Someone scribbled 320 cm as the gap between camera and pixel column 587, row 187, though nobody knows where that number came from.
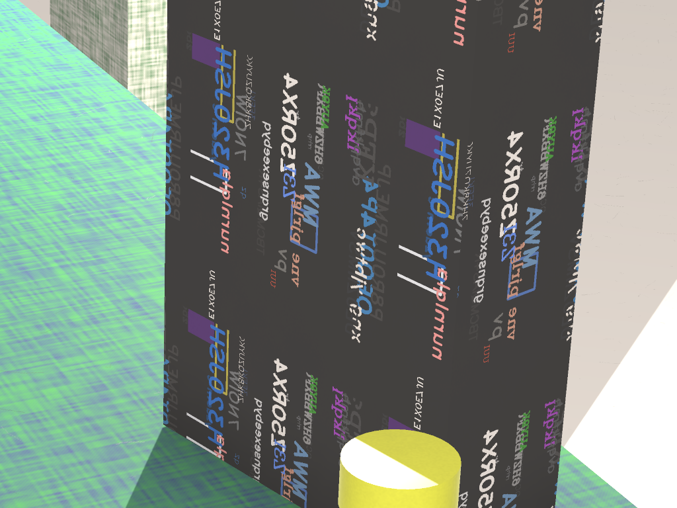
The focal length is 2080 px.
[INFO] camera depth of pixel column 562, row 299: 71.2 cm
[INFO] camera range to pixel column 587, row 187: 324 cm
